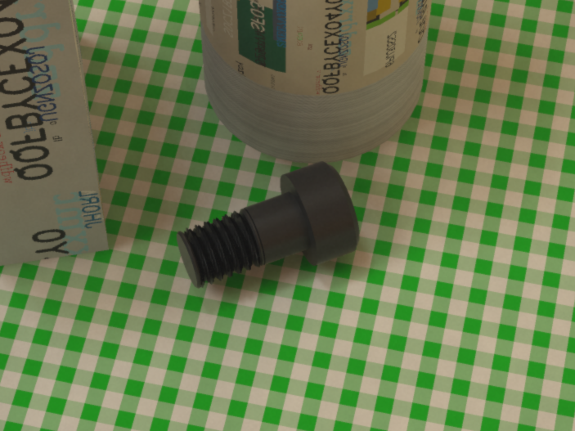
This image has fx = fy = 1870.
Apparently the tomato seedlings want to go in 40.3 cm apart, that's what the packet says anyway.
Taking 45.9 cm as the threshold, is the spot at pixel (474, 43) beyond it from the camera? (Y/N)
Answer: Y
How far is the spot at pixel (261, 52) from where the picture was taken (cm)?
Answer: 58.2 cm or so.
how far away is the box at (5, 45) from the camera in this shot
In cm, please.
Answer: Looks like 51 cm.
